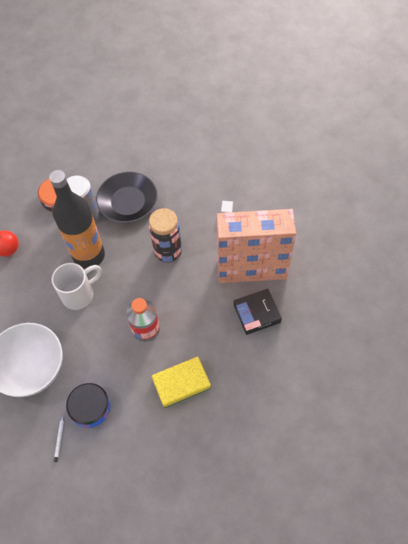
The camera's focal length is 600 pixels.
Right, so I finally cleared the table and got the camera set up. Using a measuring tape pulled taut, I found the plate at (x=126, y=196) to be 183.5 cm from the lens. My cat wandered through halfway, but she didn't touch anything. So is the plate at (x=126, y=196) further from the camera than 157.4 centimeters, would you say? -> Yes.
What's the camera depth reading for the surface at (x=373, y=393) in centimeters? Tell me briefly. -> Depth: 153.5 centimeters.
